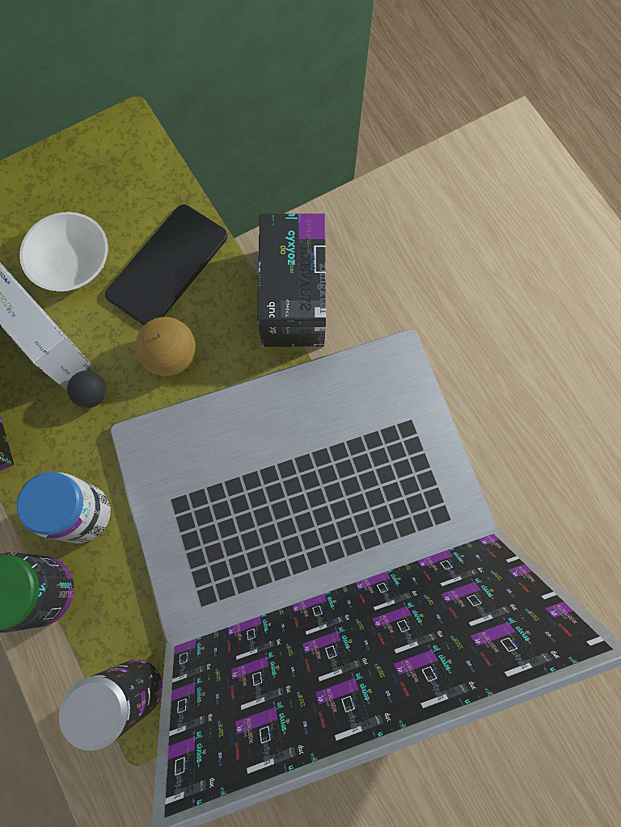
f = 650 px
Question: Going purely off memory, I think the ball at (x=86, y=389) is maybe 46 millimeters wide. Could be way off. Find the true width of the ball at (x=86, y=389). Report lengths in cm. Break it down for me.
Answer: Depth ≈ 67.4 cm
Opposite edges: (67, 389), (106, 389)
Apparent span = 106 - 67 = 39 px
Real span = depth · apparent span / focal length = 67.4 · 39 / 650 = 4.0 cm
